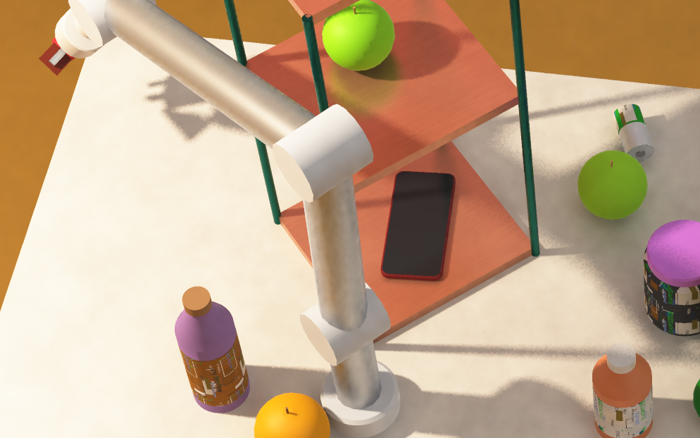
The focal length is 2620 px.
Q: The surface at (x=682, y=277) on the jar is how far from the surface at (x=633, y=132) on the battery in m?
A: 0.27
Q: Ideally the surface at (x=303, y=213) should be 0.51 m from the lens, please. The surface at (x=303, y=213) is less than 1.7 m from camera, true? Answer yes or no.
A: no
